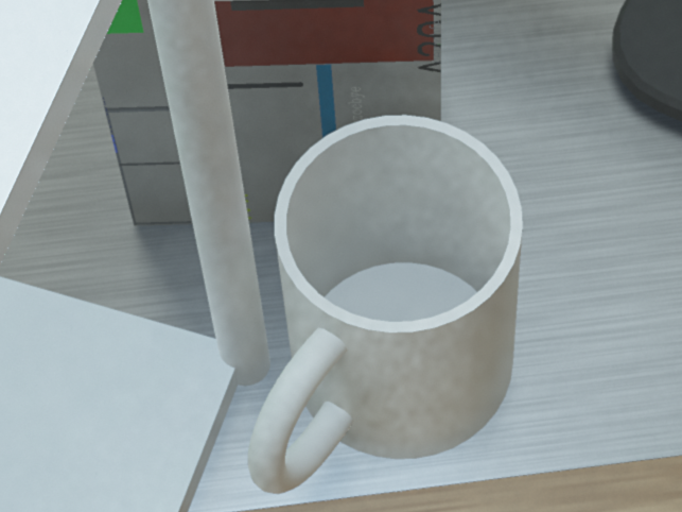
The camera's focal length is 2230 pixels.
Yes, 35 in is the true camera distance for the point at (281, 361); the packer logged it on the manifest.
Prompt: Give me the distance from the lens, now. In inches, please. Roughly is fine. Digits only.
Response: 35

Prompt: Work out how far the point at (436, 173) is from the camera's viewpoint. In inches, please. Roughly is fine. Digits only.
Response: 33

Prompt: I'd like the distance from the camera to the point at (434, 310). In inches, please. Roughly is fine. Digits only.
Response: 35

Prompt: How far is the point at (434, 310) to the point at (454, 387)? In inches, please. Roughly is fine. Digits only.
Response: 3

